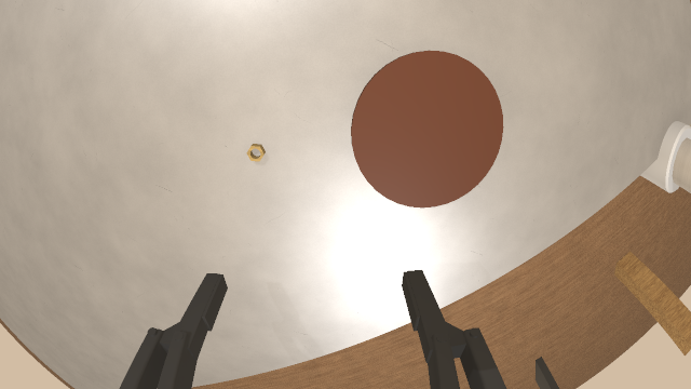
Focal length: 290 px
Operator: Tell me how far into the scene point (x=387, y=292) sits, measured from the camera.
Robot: 232 millimeters
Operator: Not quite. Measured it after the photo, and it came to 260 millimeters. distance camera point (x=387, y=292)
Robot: 260 millimeters
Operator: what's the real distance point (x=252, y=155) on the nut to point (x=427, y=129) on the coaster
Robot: 121 millimeters
